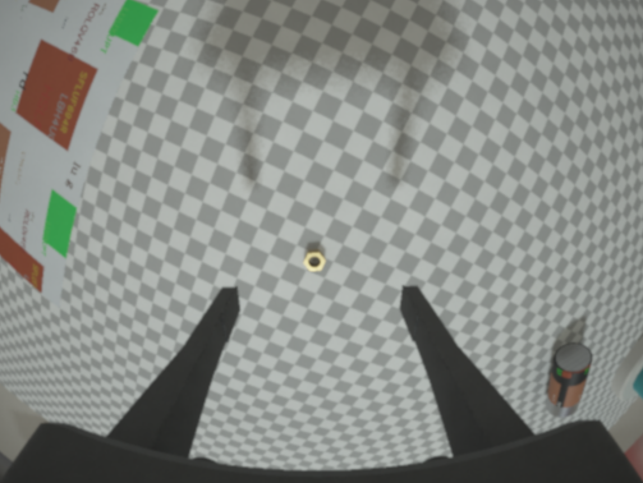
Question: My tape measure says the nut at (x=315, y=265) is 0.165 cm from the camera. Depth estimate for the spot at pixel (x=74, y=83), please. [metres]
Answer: Estimated at 0.128 meters.

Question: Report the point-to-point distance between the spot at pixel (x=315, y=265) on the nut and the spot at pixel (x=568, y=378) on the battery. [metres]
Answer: Looks like 0.208 meters.

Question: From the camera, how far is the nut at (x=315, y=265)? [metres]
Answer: I think there's been a mix-up: it looks like 0.165 meters, not 0.165 cm.

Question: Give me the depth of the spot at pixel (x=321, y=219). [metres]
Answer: It's about 0.159 meters away.

